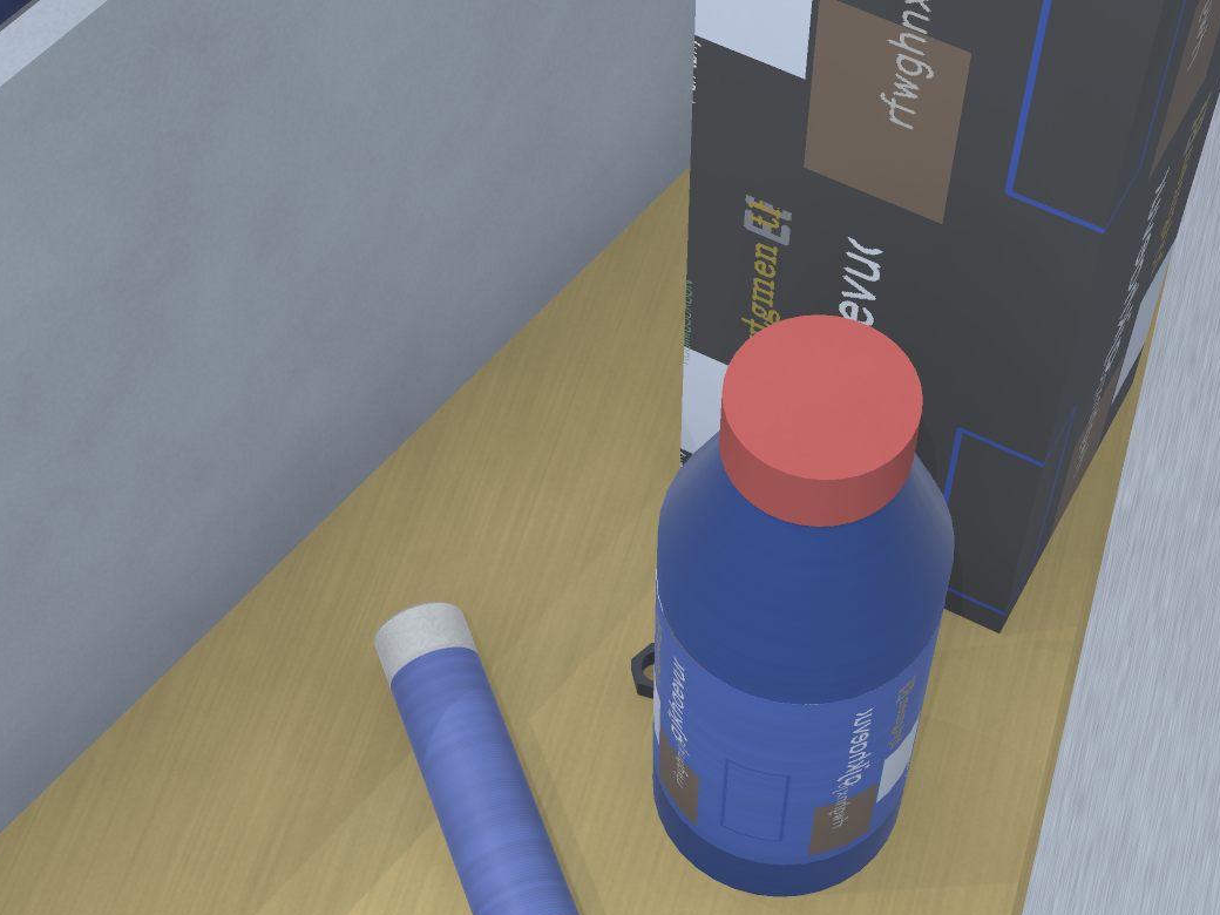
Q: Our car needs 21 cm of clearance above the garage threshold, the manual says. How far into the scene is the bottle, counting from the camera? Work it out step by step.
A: Actual size ~ 4.7 cm
Edges: (656, 576), (938, 634)
Size in the image = sqrt((938 - 656)**2 + (634 - 576)**2) = 288 px
Focal length ~ 2510 px
Distance from the camera = focal length * actual size / size in the image = 2510 * 4.7 / 288 = 41.0 cm
